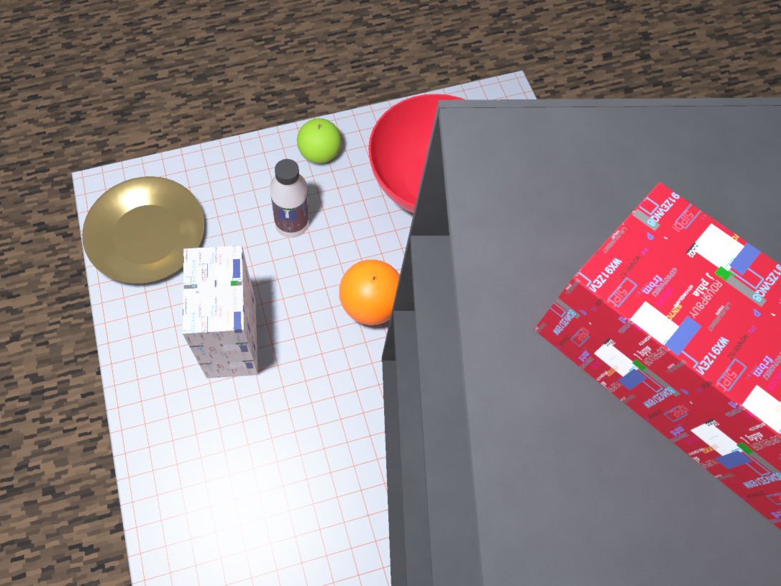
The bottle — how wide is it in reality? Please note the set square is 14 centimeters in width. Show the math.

Depth ≈ 88.8 cm
Opposite edges: (271, 199), (307, 196)
Span in pixels = √((307 - 271)² + (199 - 196)²) = 36 px
Focal length ≈ 700 px
True span = depth × span in pixels / focal length = 88.8 × 36 / 700 = 4.6 cm
